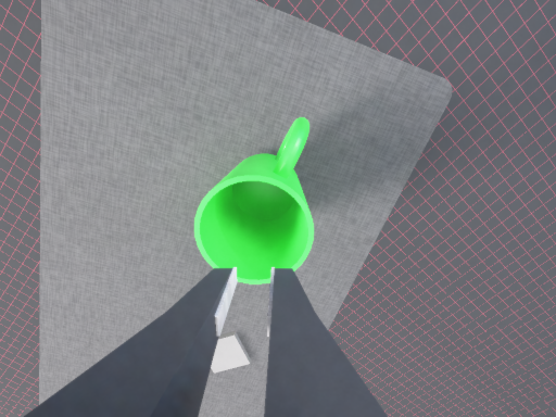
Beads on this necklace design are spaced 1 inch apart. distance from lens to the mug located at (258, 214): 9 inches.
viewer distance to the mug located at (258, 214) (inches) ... 9
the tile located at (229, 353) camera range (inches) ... 11
